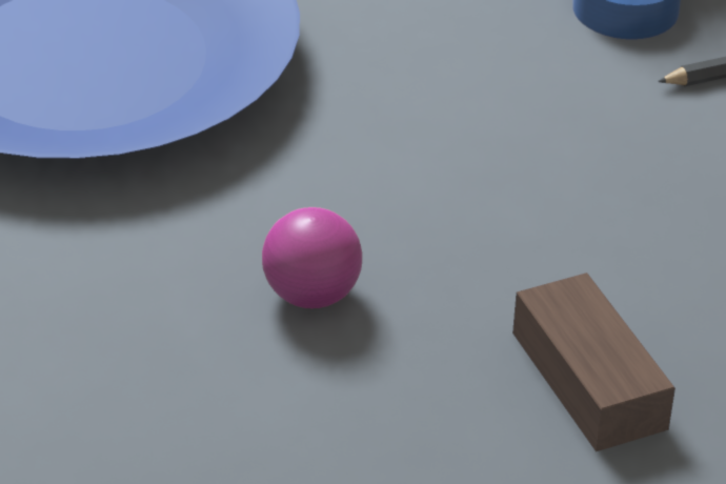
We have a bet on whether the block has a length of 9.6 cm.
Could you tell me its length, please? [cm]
7.3 cm
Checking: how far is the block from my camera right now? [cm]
83.6 cm
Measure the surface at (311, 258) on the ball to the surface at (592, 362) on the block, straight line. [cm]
11.5 cm
